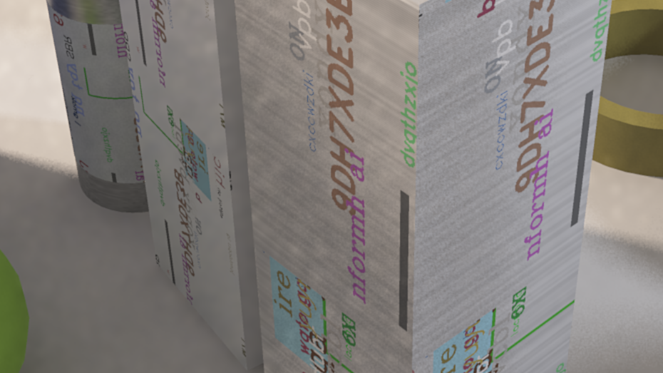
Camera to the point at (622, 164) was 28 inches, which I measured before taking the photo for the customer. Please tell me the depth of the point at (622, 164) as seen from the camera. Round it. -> 28 inches.
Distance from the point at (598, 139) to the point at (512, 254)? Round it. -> 10 inches.
